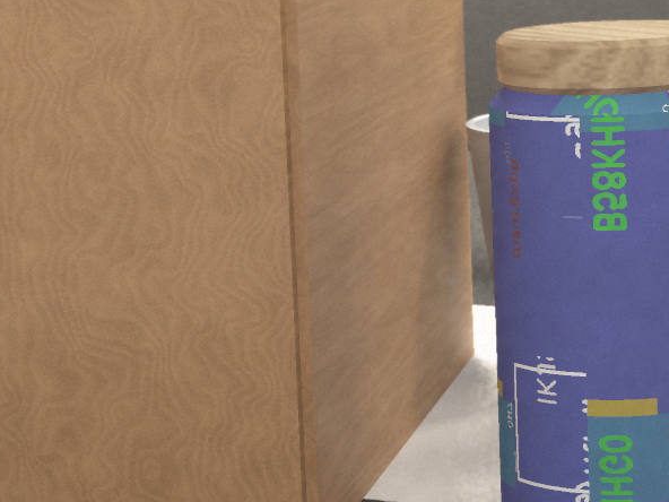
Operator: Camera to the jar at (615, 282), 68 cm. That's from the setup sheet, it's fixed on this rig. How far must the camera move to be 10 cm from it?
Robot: 58 cm
